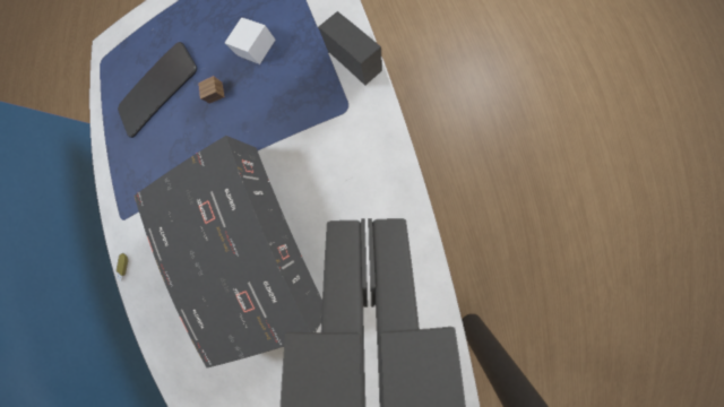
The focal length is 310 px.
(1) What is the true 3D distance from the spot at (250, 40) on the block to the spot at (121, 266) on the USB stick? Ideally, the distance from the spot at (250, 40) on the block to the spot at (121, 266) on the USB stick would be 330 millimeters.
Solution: 397 millimeters.
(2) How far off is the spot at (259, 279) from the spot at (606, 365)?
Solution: 1659 millimeters.
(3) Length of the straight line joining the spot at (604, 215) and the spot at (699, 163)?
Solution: 872 millimeters.
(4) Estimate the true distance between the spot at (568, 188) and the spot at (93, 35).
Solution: 2746 millimeters.
